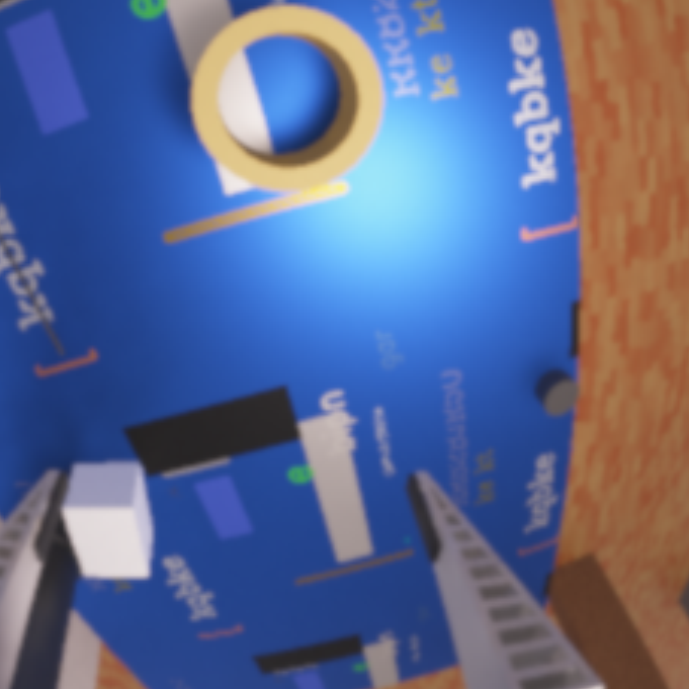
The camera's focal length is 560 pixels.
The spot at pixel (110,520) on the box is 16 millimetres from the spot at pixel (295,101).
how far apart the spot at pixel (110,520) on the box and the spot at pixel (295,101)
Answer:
About 326 millimetres, going by the photo. Is 16 millimetres a typo?
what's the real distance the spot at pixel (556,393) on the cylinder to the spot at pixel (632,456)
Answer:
About 1299 millimetres
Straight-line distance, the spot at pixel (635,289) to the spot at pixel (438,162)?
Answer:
About 1070 millimetres
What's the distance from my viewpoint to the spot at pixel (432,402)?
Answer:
About 457 millimetres
